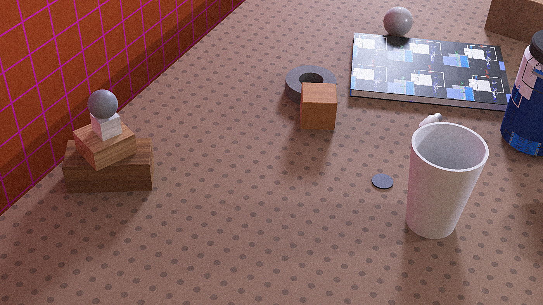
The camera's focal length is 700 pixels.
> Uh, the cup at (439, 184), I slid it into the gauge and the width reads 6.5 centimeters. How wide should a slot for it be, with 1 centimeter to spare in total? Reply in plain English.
It works out to 7.5 centimeters.
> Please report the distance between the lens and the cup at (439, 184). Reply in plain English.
Depth: 66.7 centimeters.
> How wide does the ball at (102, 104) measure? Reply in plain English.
3 centimeters
